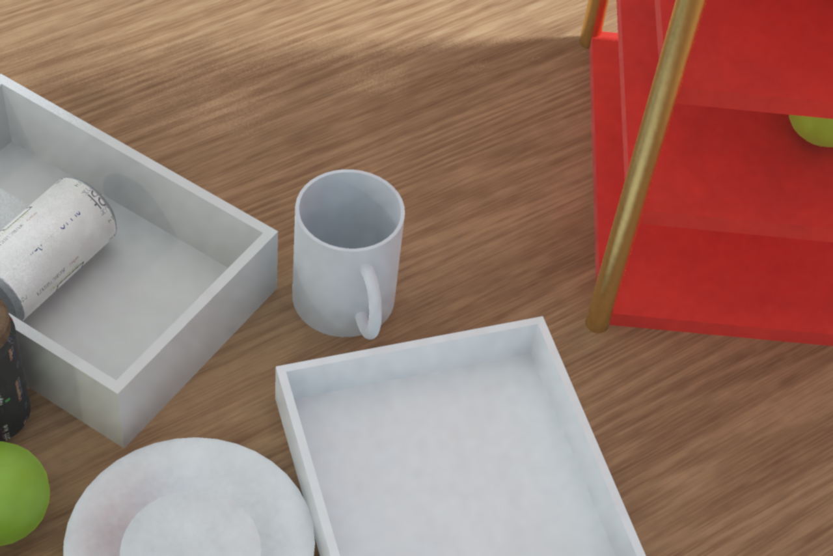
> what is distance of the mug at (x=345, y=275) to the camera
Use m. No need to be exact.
Approximately 1.2 m.
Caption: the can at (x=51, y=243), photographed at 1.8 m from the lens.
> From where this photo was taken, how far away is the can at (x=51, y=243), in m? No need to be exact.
1.8 m.
